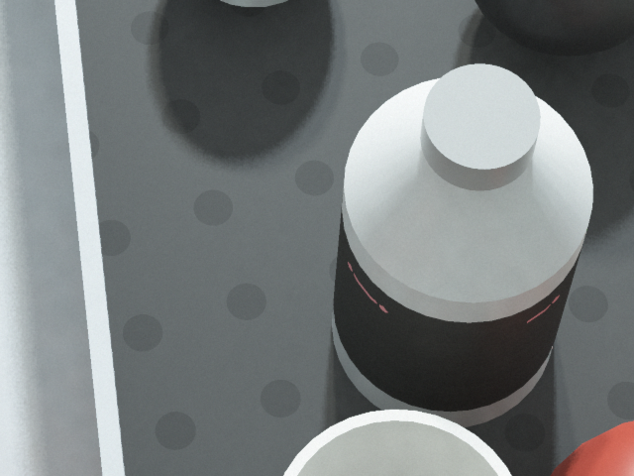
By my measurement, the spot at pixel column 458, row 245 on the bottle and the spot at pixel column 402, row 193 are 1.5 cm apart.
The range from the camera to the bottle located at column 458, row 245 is 53.5 cm.
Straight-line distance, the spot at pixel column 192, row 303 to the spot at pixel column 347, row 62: 7.2 cm.
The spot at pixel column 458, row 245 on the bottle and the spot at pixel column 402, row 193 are 1.5 cm apart.
